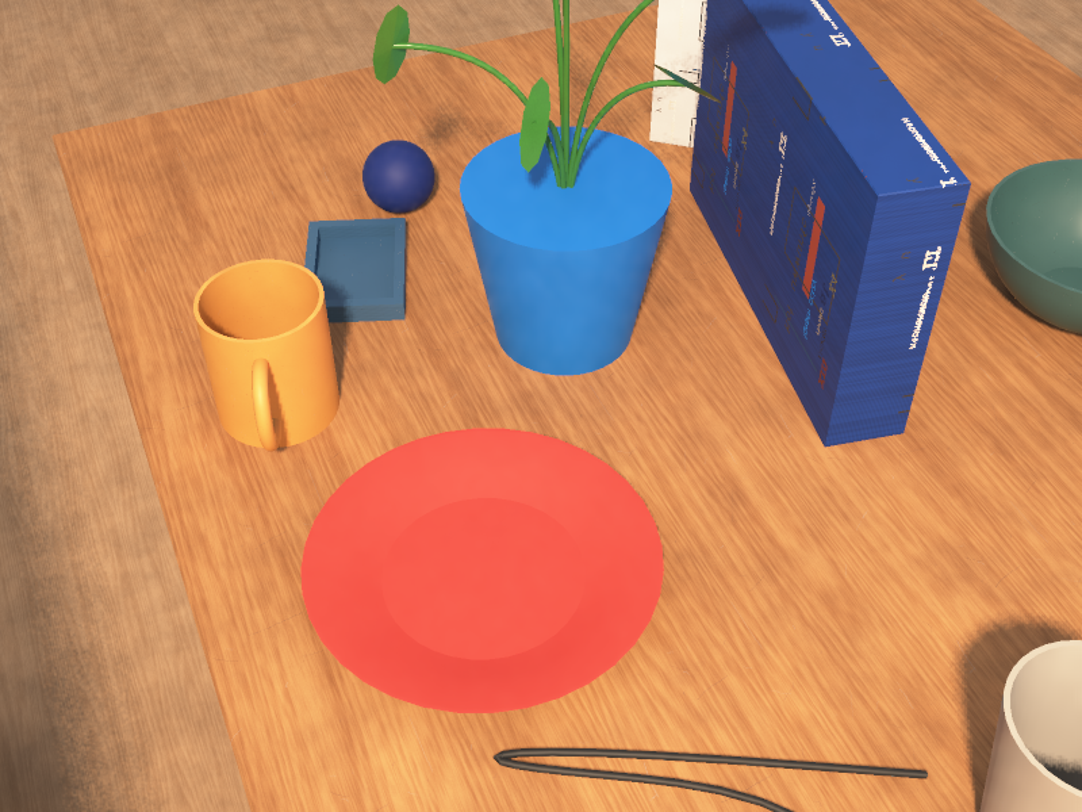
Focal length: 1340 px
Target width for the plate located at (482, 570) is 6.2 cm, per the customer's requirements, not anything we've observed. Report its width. 21.1 cm
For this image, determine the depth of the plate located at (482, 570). 80.3 cm
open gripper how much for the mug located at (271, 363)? 8 cm
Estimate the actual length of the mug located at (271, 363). 12.2 cm
